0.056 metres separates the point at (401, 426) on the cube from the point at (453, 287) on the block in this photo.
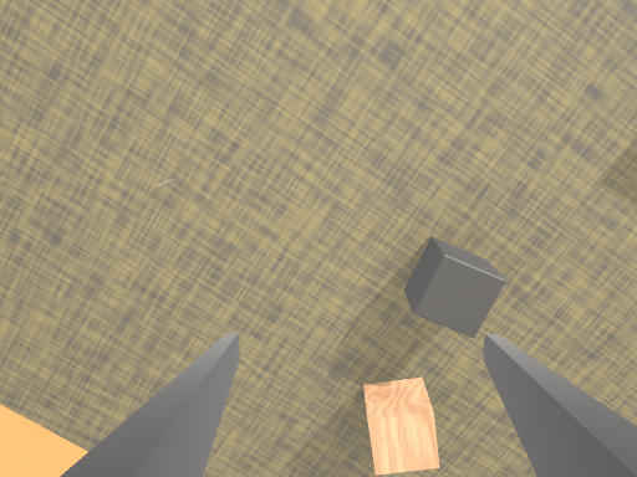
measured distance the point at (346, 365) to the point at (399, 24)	0.129 metres
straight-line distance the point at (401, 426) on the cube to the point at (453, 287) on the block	0.056 metres
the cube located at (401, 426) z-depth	0.188 metres
